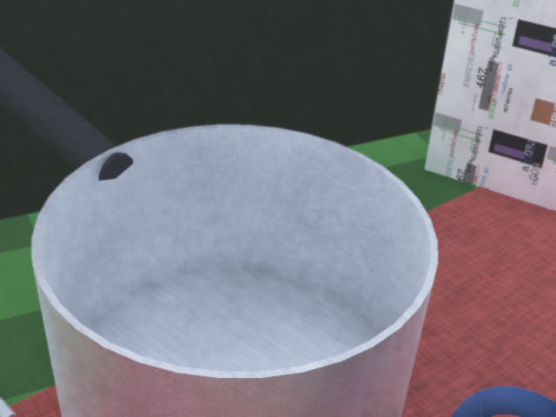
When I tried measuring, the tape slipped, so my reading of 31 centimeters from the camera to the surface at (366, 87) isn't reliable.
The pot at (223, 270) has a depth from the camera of 49 centimeters.
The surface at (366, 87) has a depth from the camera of 102 centimeters.
